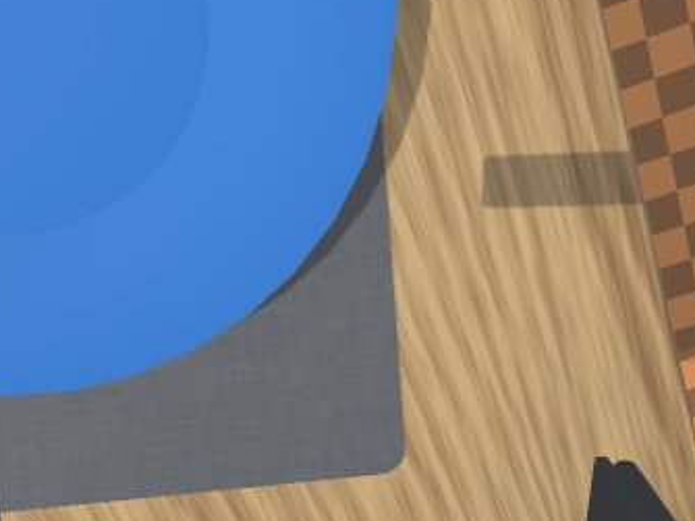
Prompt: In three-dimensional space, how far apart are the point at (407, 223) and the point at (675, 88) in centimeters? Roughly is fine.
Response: 76 cm

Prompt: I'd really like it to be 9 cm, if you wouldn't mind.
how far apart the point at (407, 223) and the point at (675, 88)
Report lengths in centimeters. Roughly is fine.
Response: 76 cm

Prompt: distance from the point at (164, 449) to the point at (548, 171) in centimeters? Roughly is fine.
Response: 16 cm

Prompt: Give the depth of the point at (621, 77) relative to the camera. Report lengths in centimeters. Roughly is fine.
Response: 84 cm

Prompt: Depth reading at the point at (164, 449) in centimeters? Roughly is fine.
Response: 25 cm

